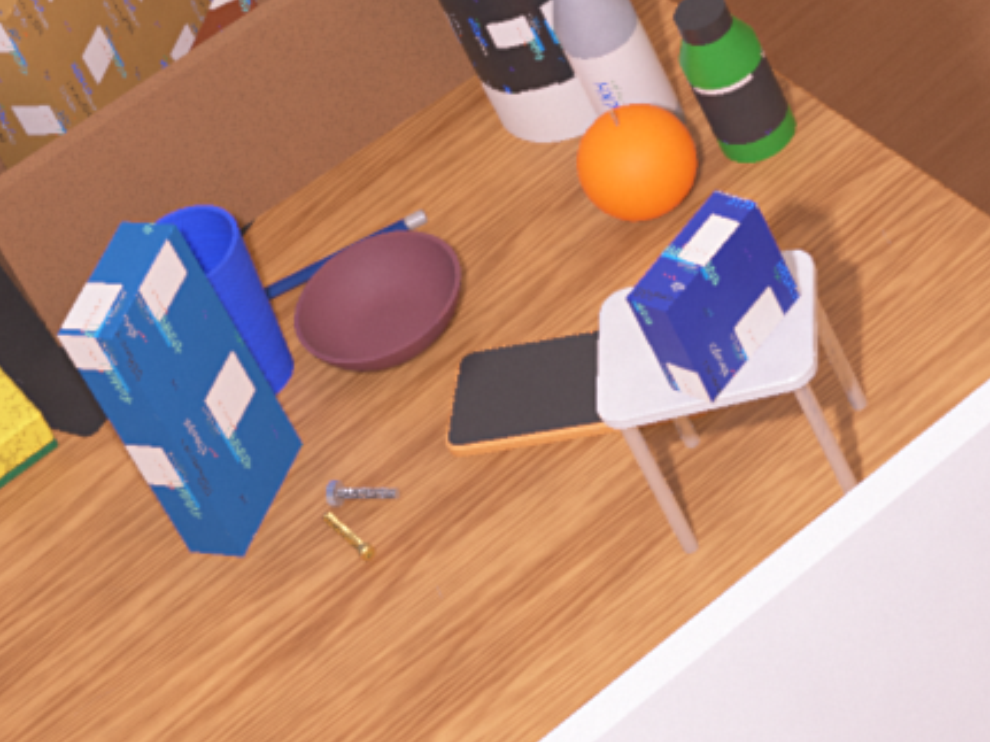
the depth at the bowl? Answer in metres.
3
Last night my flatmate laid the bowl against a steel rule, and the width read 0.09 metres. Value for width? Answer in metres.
0.09
